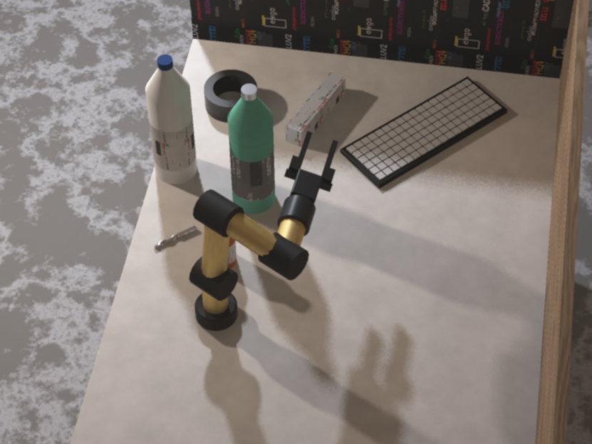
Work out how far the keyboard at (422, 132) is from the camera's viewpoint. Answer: ~3.11 meters
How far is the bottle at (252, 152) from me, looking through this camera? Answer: ~2.85 meters
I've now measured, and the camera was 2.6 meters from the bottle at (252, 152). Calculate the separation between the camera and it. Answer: 2.6 meters
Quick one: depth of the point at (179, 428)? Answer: ~2.43 meters
